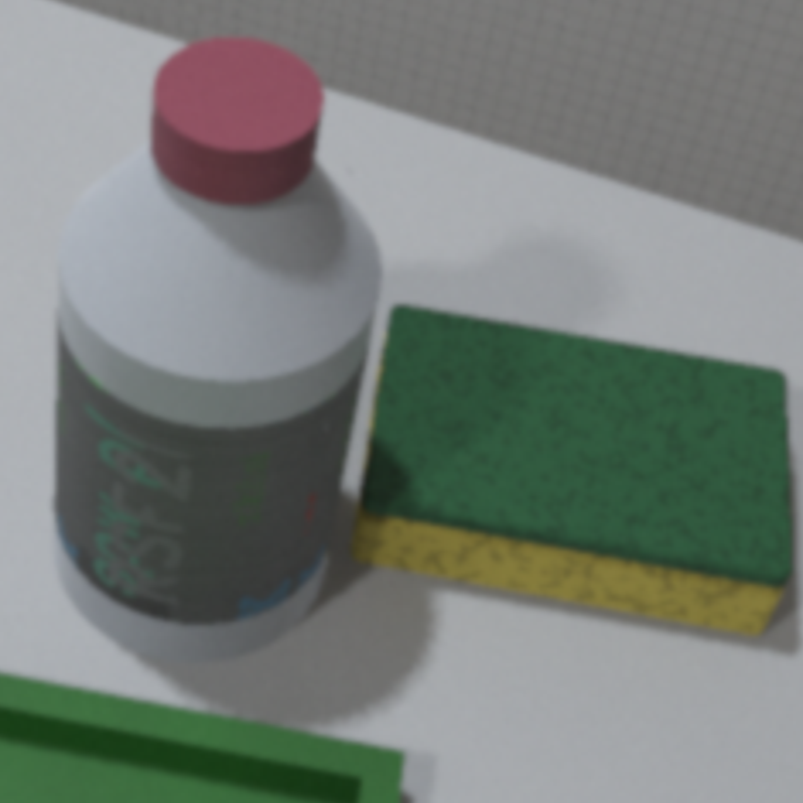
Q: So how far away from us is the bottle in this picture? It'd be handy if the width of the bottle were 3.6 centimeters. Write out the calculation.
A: Actual span ≈ 5.8 cm
Endpoints: (60, 345), (367, 354)
Span in pixels = sqrt((367 - 60)^2 + (354 - 345)^2) = 307 px
Focal length ≈ 1940 px
Distance = focal length * actual span / span in pixels = 1940 * 5.8 / 307 = 36.7 cm
